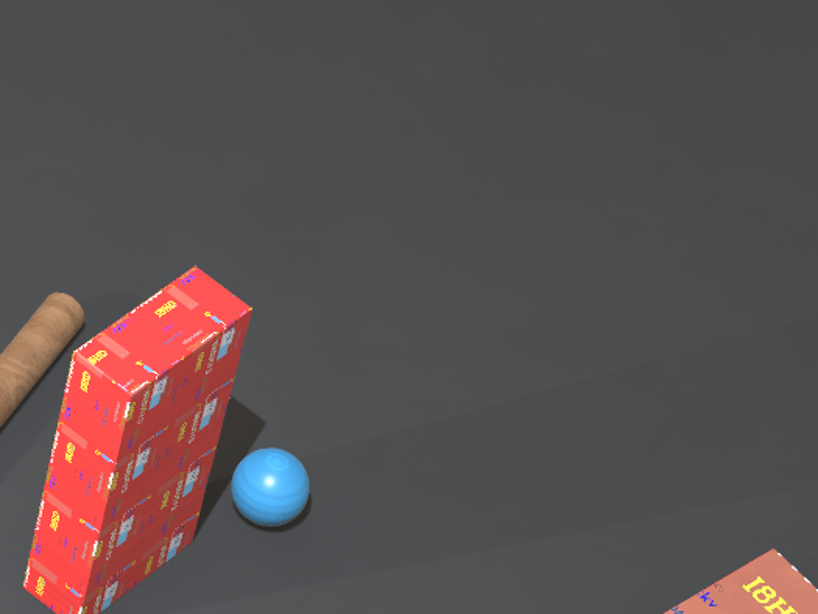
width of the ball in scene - 4 centimetres
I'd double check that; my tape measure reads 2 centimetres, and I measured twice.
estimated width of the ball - 2 centimetres
